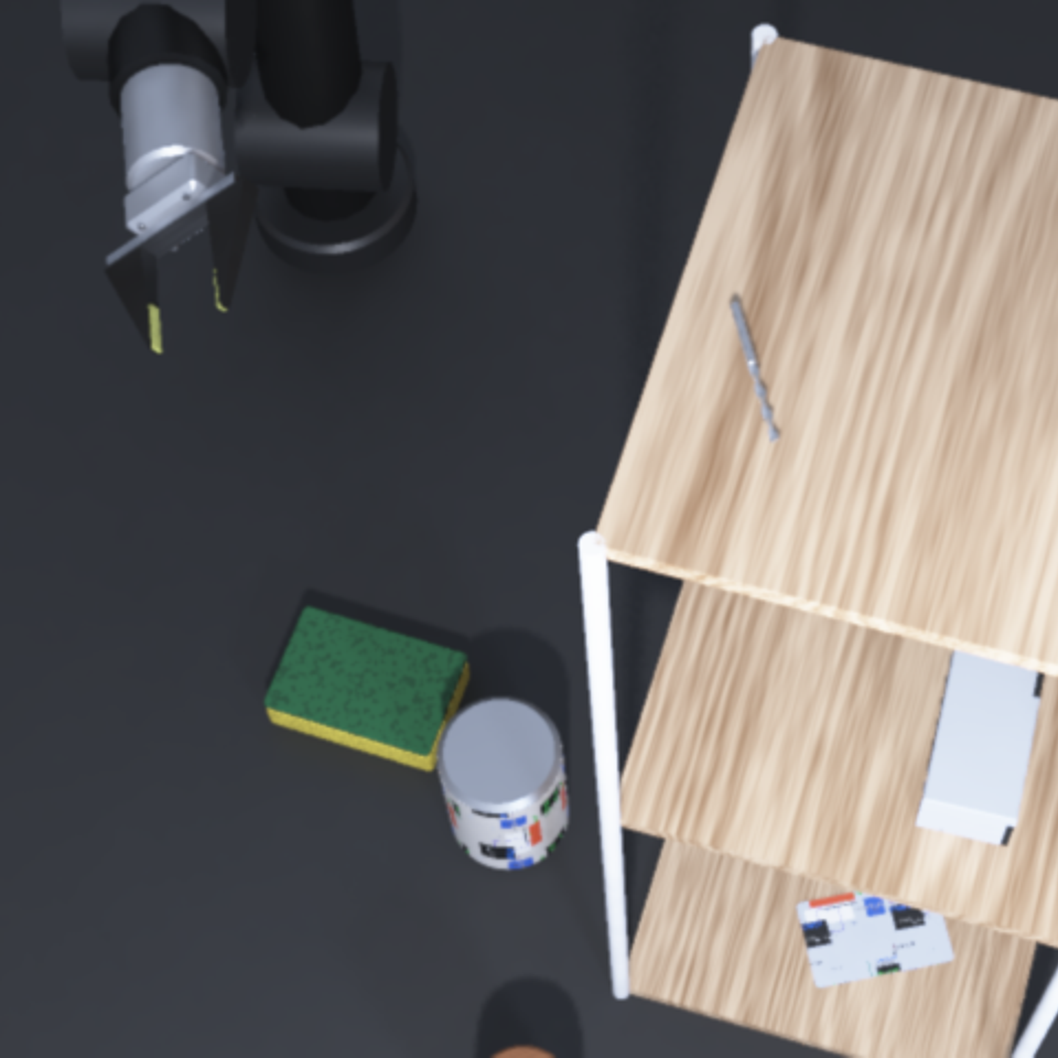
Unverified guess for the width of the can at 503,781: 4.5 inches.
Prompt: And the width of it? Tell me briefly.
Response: Maybe 2.8 inches.

